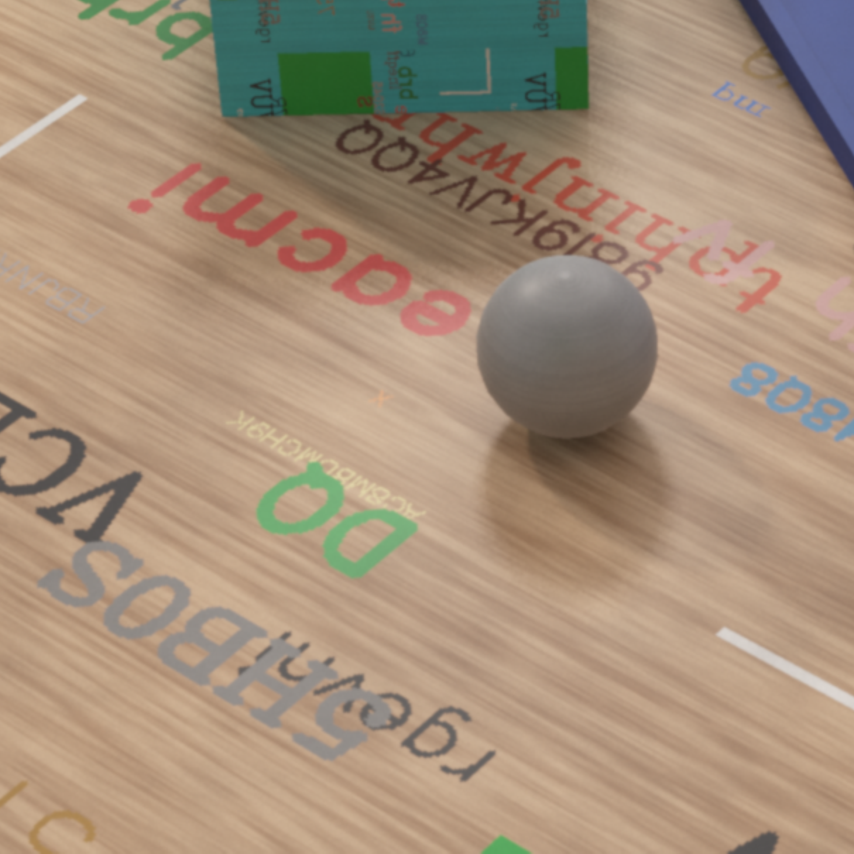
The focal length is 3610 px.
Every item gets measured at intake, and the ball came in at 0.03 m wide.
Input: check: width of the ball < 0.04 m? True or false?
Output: True
